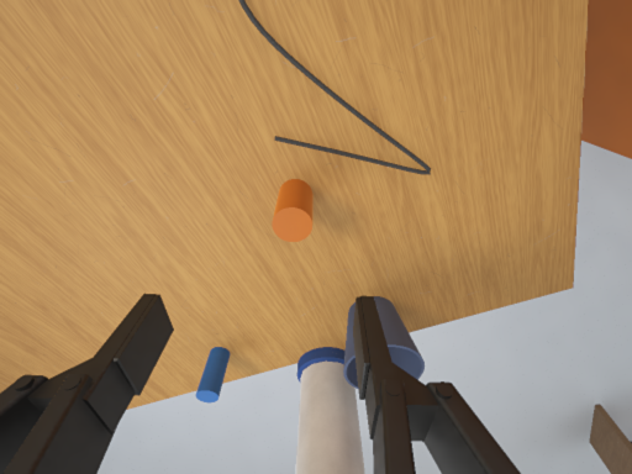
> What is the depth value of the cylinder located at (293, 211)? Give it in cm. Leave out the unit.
24.6
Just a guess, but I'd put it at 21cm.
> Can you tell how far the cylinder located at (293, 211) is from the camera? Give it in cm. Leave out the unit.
24.6
